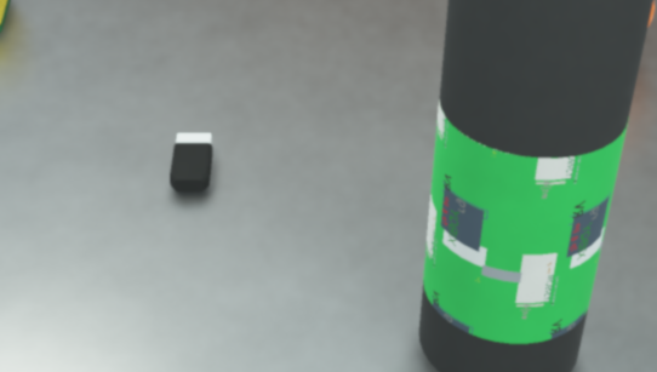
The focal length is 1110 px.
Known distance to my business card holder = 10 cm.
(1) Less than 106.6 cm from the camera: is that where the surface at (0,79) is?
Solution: yep
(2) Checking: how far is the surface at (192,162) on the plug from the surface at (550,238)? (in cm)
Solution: 28.3 cm
